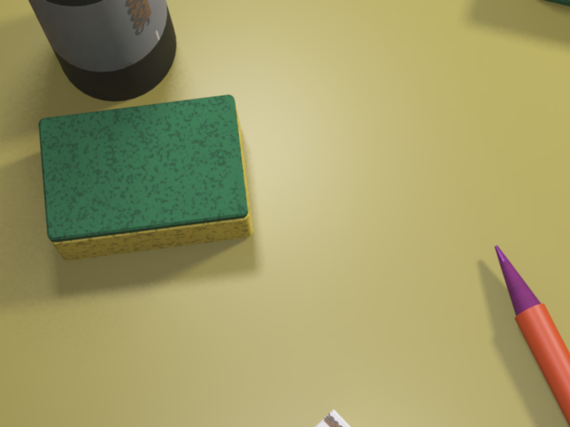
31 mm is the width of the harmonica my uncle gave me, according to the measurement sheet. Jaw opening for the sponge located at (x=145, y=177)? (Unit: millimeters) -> 94 millimetres
